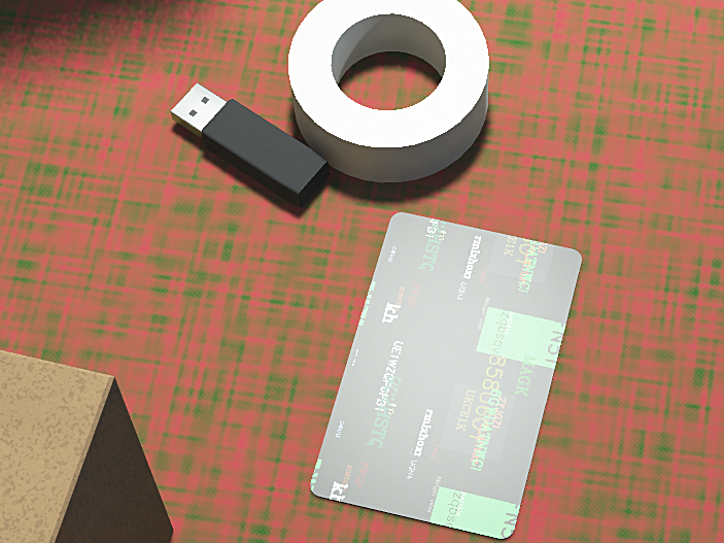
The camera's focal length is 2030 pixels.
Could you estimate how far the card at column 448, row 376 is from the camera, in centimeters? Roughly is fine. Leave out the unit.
54
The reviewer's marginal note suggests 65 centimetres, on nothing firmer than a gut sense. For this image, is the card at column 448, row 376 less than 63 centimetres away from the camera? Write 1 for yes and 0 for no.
1
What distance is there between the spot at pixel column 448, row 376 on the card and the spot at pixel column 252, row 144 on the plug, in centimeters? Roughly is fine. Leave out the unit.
9
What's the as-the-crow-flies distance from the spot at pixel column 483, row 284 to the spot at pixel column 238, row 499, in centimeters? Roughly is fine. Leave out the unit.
9
